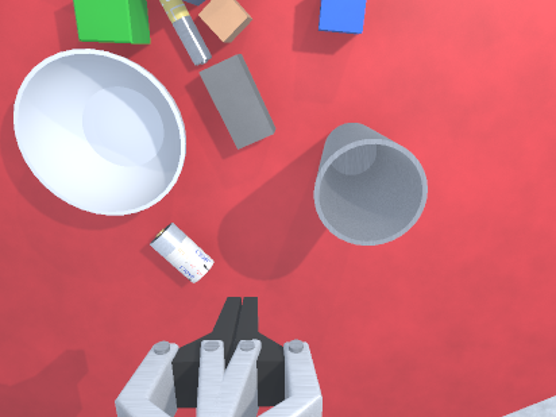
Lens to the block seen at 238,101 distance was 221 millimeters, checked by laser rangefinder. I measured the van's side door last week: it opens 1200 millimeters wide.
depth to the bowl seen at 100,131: 247 millimeters.
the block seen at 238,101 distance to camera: 221 millimeters.
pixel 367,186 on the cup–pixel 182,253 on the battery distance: 120 millimeters.
